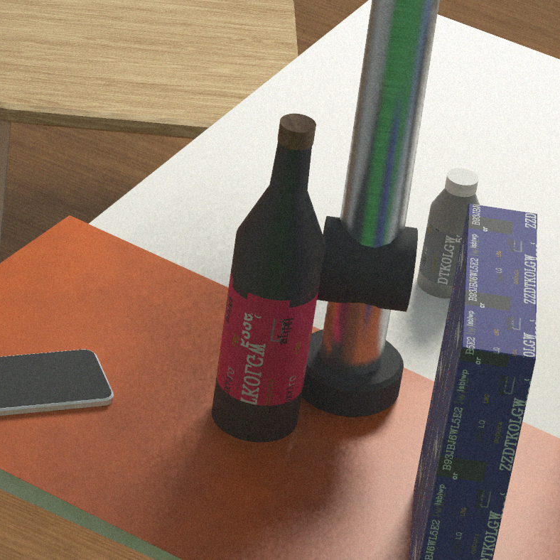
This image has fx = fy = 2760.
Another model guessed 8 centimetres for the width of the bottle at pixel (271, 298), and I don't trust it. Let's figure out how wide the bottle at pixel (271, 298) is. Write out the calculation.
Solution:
Depth: about 232.6 cm
Opposite edges: (231, 271), (319, 283)
Span in pixels = sqrt((319 - 231)^2 + (283 - 271)^2) = 89 px
Actual span = depth * span in pixels / focal length = 232.6 * 89 / 2760 = 7.5 cm
